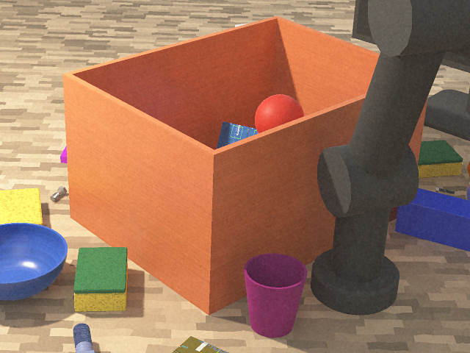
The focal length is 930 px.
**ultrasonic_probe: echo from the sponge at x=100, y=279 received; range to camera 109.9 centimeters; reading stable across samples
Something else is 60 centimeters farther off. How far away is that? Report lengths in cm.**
169.9 centimeters

